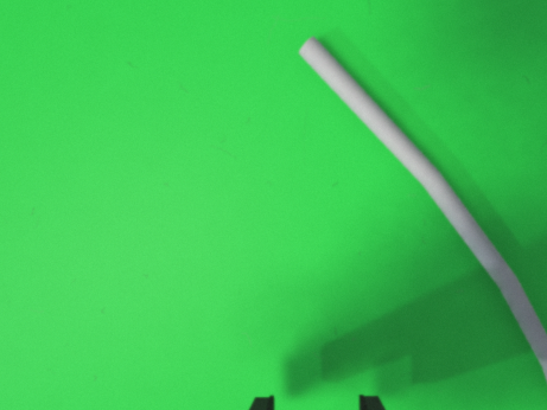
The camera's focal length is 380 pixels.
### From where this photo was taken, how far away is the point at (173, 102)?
11.5 centimeters

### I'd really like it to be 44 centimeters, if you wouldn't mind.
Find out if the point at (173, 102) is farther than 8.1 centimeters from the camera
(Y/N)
Y

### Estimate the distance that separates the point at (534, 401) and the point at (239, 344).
10.2 centimeters

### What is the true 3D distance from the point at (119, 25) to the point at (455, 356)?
14.2 centimeters

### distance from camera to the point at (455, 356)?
11.5 centimeters

